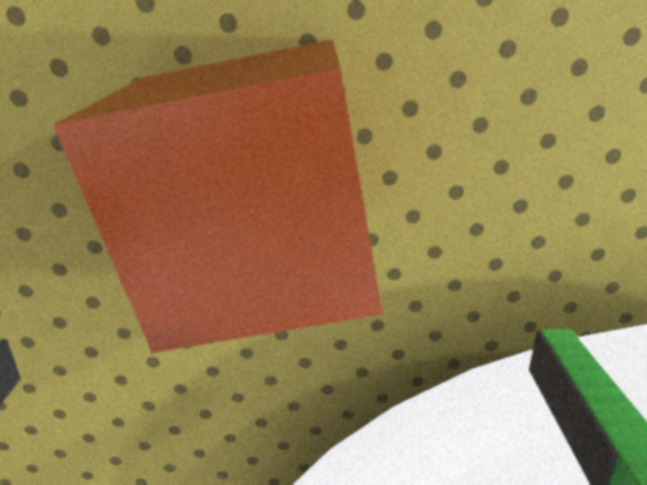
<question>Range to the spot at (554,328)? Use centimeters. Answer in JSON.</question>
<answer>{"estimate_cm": 15}</answer>
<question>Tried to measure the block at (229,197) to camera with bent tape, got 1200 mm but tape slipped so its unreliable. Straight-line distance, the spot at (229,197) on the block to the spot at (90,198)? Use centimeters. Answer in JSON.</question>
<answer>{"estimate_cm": 2.2}</answer>
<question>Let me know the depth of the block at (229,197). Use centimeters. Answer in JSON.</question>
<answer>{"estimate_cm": 8.4}</answer>
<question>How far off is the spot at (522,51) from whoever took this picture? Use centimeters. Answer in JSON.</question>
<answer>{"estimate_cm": 11.6}</answer>
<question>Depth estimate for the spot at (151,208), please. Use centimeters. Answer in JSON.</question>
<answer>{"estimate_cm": 8.5}</answer>
